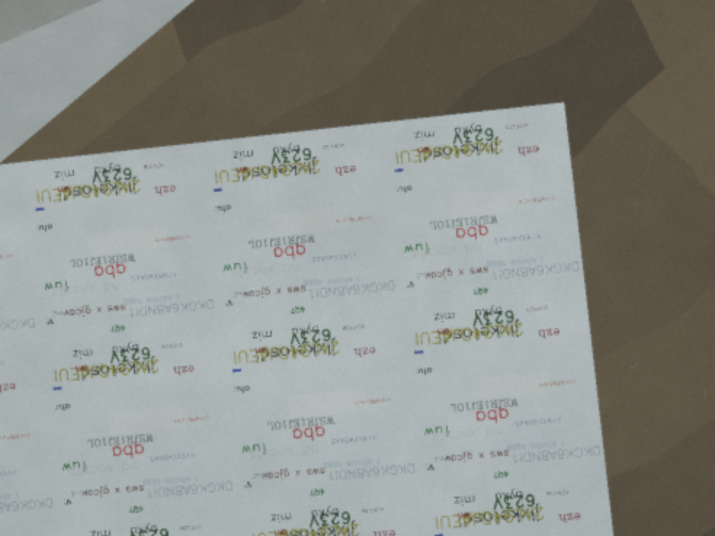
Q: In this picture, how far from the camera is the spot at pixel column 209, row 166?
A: 26.8 cm
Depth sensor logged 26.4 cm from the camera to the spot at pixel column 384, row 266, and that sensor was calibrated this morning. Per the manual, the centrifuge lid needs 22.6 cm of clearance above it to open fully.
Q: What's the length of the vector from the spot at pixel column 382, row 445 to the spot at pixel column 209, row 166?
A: 10.7 cm
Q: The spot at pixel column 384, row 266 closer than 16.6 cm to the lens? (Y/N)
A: N
